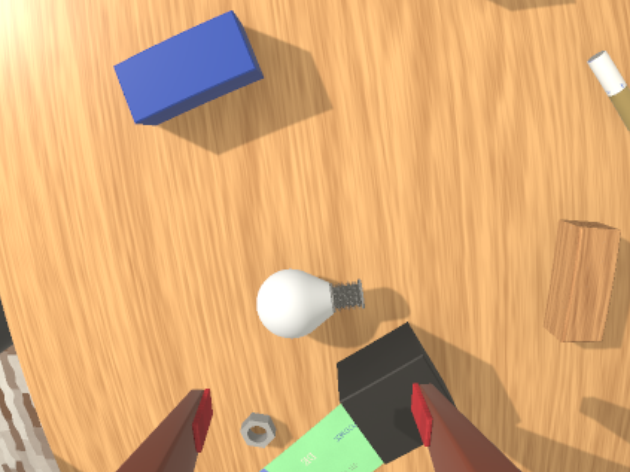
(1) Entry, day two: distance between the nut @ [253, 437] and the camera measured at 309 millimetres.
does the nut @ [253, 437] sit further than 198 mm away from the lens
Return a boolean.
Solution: True
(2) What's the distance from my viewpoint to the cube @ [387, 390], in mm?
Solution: 253
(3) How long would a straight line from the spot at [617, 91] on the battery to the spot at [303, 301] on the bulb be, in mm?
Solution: 224
